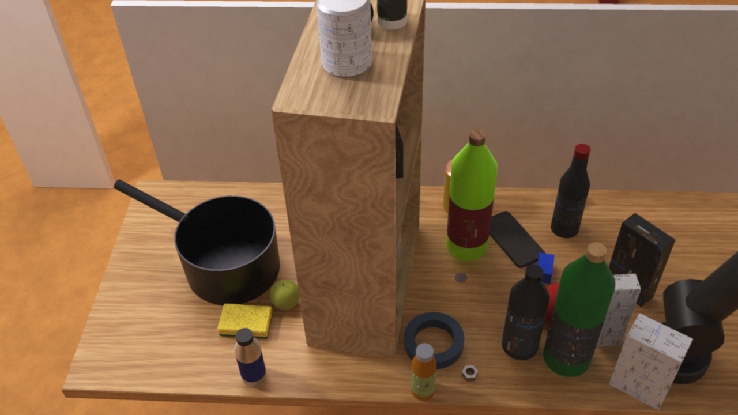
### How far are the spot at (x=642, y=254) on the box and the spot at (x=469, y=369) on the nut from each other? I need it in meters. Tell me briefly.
~0.39m

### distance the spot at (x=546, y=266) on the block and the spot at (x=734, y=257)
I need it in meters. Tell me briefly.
approx 0.4m

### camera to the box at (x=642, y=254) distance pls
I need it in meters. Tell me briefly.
Somewhere near 1.48m.

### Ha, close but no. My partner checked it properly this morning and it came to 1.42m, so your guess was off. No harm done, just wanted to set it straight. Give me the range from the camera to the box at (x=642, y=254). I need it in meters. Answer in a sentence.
It's 1.42m away.

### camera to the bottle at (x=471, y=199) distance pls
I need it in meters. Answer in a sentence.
It's 1.46m away.

